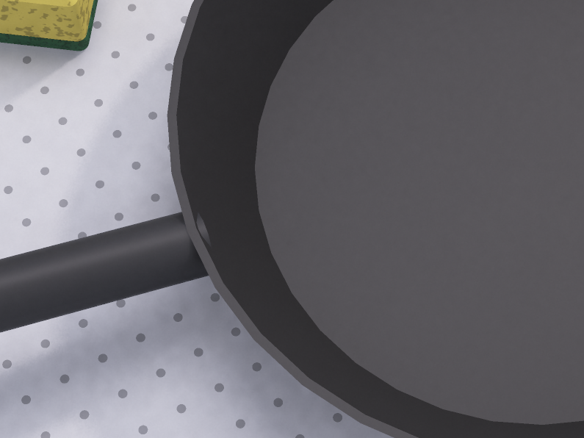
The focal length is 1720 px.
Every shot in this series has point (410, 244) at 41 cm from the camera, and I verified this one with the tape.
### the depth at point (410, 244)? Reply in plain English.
The distance between the lens and point (410, 244) is 41 cm.

